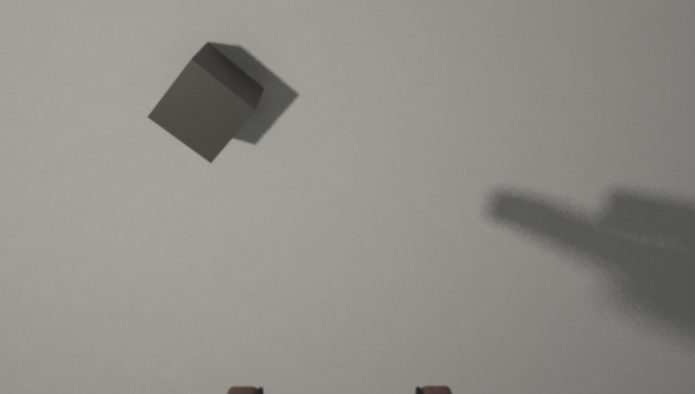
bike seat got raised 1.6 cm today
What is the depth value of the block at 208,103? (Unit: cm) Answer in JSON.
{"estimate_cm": 22.9}
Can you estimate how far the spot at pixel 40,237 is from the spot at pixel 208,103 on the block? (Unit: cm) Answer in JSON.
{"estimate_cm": 15.1}
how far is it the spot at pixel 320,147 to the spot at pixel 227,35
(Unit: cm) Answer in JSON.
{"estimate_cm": 7.3}
